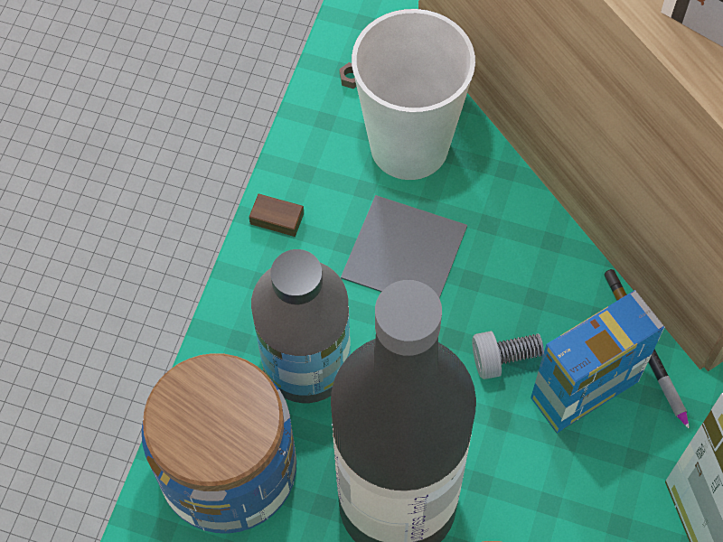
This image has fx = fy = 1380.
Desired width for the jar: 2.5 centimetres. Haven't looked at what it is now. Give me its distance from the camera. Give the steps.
Actual size ≈ 8.7 cm
Edges: (154, 474), (287, 411)
Size in the image = √((287 - 154)² + (474 - 411)²) = 147 px
Depth = focal length · actual size / size in the image = 1380 · 8.7 / 147 = 81.7 cm
